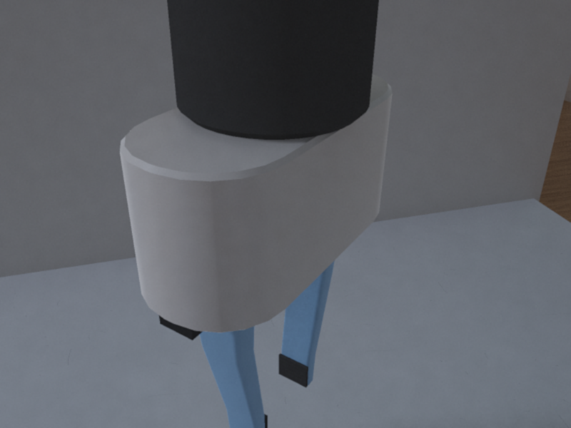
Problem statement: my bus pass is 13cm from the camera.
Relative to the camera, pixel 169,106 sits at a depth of 68cm.
